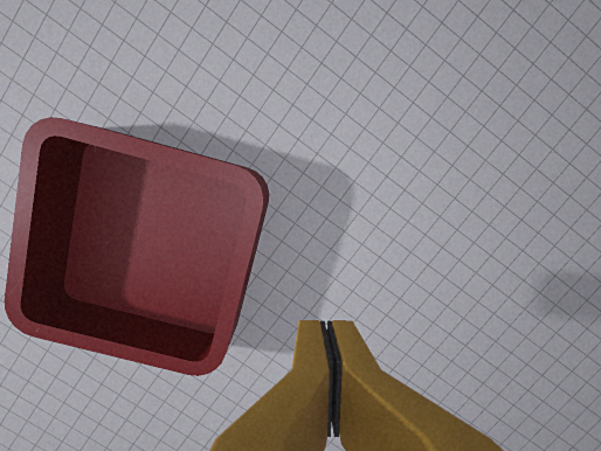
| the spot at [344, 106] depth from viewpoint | 15.8 cm |
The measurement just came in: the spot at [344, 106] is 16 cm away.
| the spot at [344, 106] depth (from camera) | 16 cm |
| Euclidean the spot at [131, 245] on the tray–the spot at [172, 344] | 5.4 cm |
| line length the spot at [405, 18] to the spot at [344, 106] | 4.7 cm |
